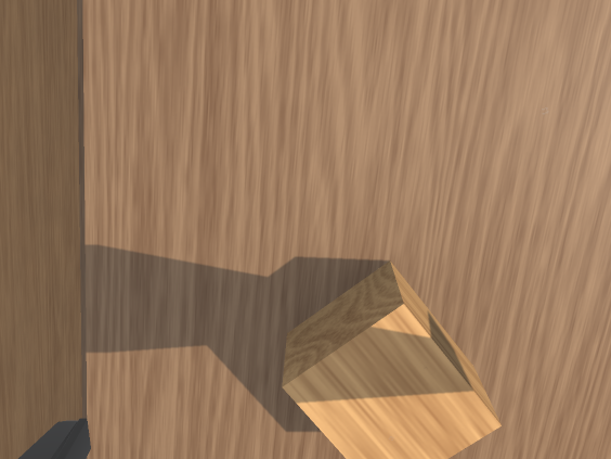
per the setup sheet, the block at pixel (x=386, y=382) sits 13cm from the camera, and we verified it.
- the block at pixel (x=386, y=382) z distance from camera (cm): 13
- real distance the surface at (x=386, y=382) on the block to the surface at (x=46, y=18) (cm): 51
